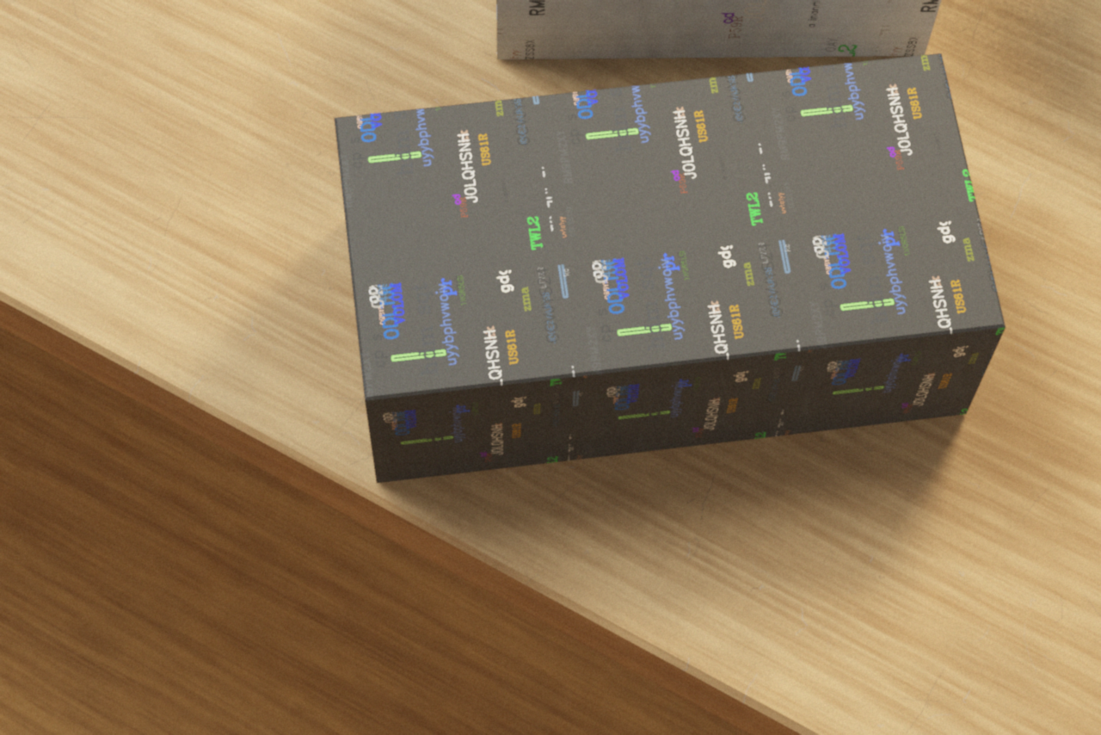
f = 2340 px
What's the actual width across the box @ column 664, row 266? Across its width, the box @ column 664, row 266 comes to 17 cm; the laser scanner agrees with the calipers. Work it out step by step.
Physical size ≈ 17.0 cm (as stated)
No estimate is needed, so the answer is 17.0 cm.
